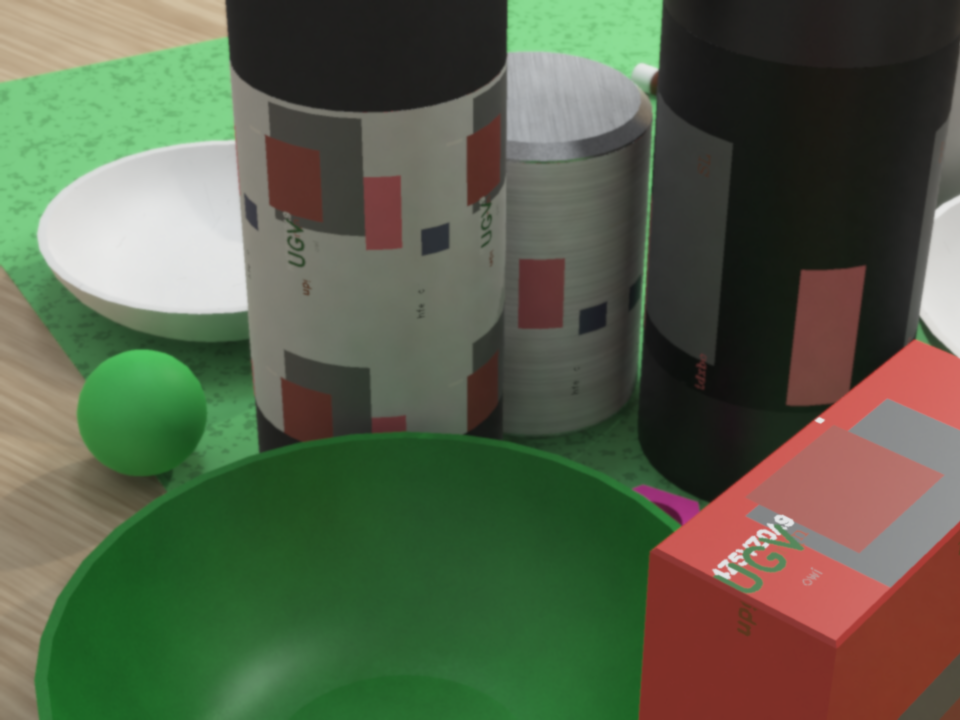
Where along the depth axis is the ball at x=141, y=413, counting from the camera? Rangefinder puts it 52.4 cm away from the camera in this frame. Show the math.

Depth ≈ 52.4 cm (as stated)
No estimate is needed, so the answer is 52.4 cm.
